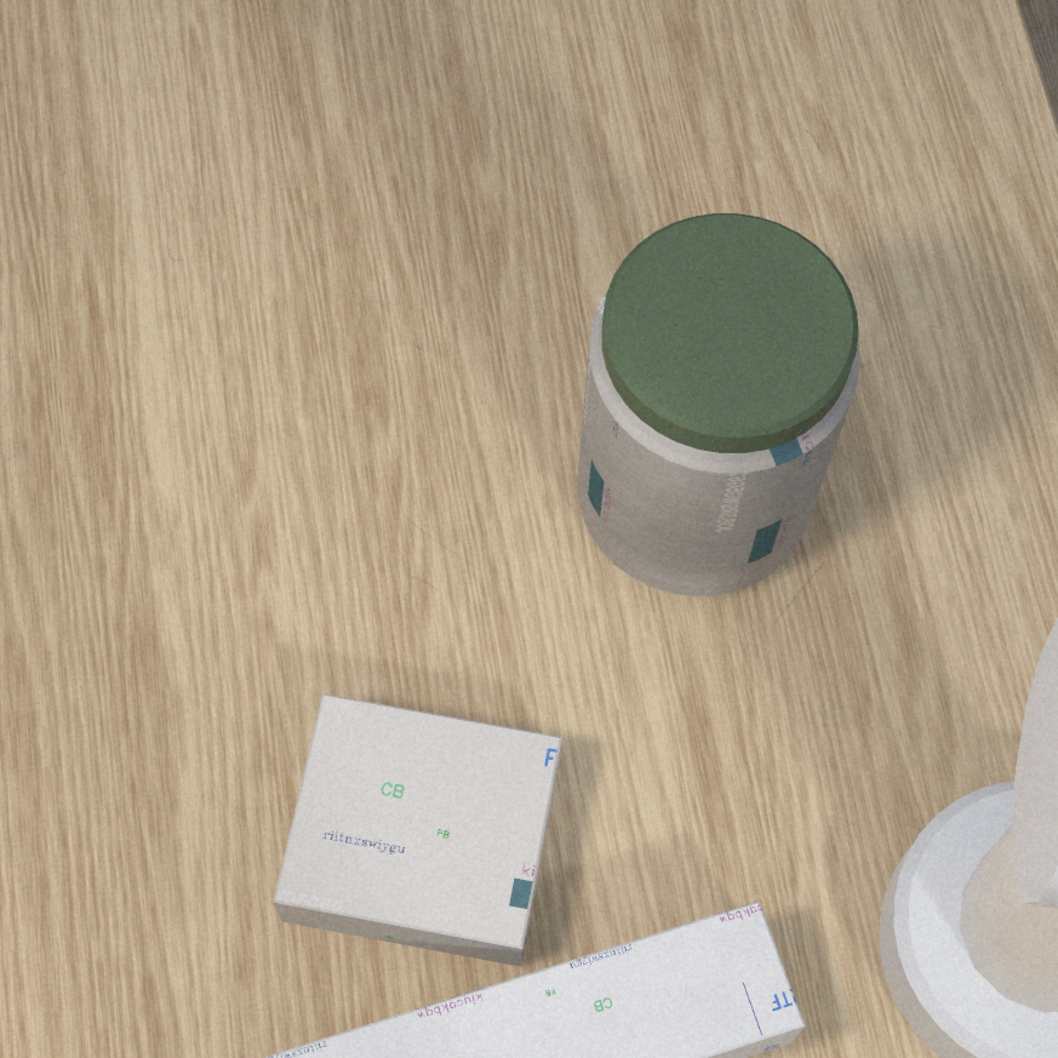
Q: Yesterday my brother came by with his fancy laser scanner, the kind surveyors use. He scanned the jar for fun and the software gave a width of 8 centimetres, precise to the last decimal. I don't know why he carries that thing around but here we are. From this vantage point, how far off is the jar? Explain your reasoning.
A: Real size ≈ 8.0 cm, as given
Opposite edges: (588, 362), (835, 445)
Size in the image = √((835 - 588)² + (445 - 362)²) = 261 px
Focal length ≈ 2040 px
Depth = focal length · real size / size in the image = 2040 · 8.0 / 261 = 62.5 cm
